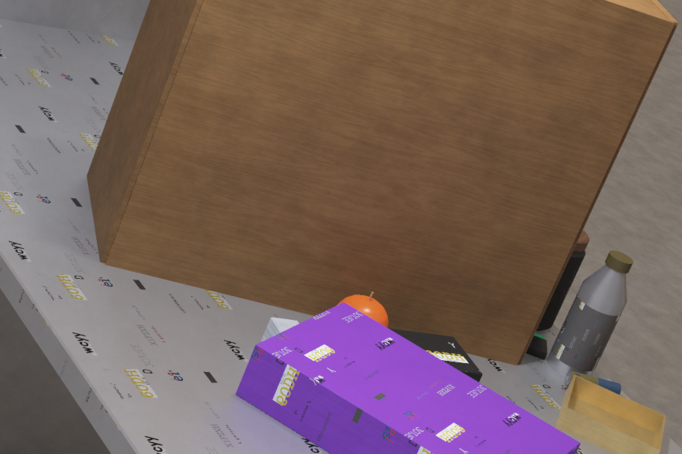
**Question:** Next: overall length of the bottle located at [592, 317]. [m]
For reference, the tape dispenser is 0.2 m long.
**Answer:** 0.16

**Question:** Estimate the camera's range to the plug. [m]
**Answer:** 2.28

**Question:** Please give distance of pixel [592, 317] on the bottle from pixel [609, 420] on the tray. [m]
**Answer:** 0.12

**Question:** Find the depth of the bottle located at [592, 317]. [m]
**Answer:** 2.22

